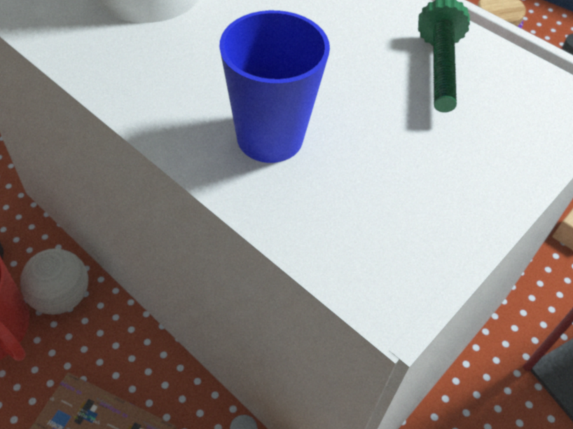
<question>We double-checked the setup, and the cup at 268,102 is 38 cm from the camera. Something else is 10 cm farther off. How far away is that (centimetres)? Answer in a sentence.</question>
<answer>Going by the figure you gave, it's 48 cm.</answer>
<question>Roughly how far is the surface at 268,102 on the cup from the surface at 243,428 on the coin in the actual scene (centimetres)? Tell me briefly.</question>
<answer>36.5 cm</answer>
